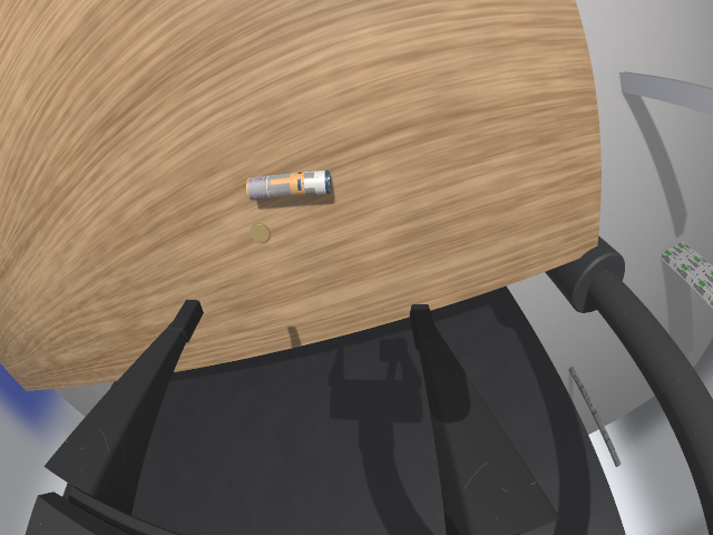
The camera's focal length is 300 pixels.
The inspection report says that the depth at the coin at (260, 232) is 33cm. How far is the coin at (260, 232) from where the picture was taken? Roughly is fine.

33cm.

